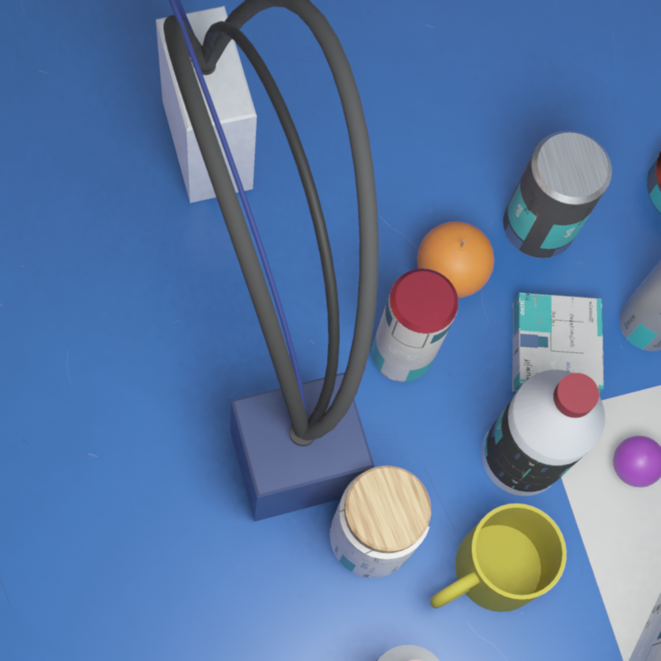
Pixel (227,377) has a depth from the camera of 110 cm.
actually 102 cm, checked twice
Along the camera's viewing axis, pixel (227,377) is 102 cm out.
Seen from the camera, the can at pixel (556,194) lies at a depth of 97 cm.
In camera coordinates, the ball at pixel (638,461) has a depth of 98 cm.
